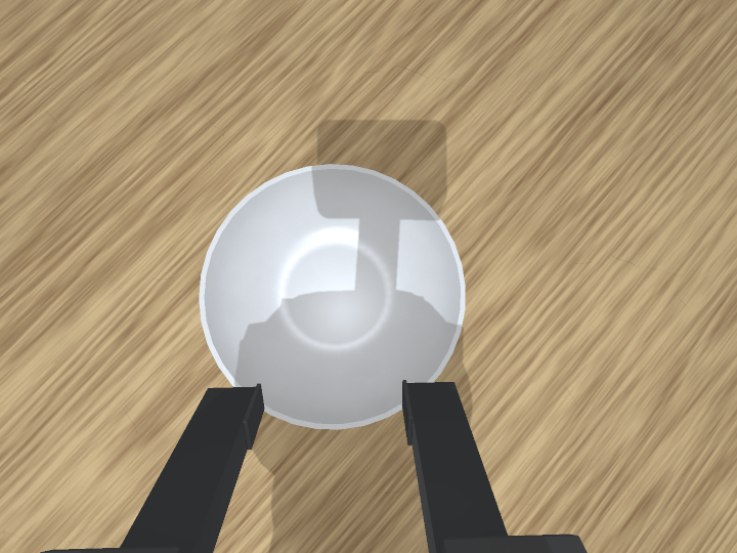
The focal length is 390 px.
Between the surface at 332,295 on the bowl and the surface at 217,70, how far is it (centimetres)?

Around 18 cm.

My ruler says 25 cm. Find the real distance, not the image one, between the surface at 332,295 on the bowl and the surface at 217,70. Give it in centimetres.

25 cm

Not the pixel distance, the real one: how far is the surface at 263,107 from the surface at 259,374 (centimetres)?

26 cm

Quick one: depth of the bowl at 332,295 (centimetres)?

36 cm from the camera.

